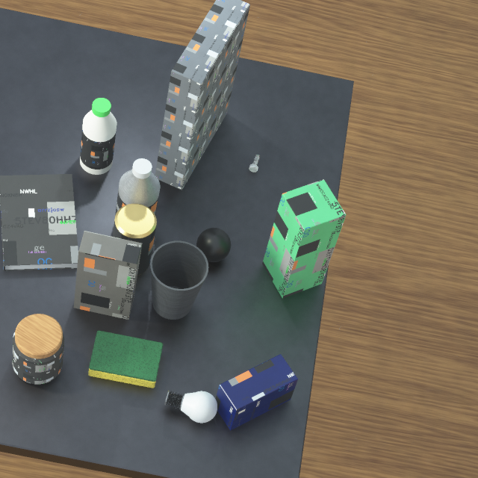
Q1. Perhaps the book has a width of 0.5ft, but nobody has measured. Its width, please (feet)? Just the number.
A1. 0.4

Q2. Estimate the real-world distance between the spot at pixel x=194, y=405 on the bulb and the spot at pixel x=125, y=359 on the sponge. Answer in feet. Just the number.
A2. 0.4

